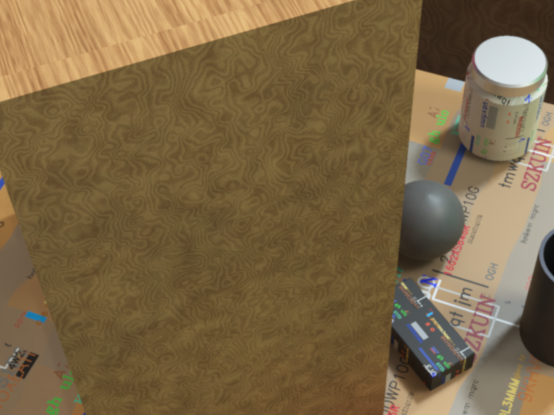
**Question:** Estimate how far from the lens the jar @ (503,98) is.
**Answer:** I'd estimate 92 cm.

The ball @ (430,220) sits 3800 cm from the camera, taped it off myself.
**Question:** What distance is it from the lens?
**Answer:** It looks closer to 86.7 cm, so I'd double-check that 3800 cm.

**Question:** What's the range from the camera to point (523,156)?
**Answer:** About 98.5 cm from the camera.

